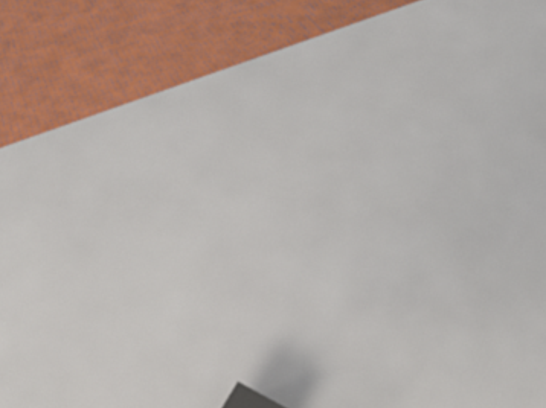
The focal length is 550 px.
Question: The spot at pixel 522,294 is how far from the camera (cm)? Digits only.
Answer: 29.7

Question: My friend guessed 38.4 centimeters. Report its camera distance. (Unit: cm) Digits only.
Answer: 29.7

